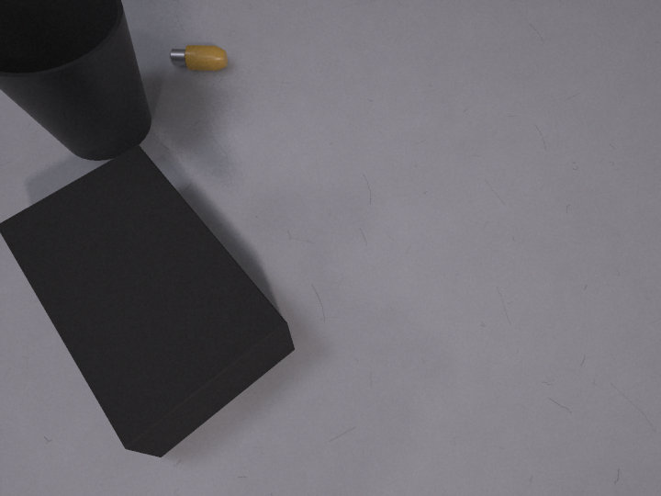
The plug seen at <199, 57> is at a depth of 352 mm.
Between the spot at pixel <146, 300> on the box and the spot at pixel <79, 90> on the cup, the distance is 132 mm.
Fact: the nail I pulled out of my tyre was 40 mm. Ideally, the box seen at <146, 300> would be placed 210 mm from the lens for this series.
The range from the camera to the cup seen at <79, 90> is 264 mm.
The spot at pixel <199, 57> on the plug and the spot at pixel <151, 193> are 149 mm apart.
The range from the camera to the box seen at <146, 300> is 226 mm.
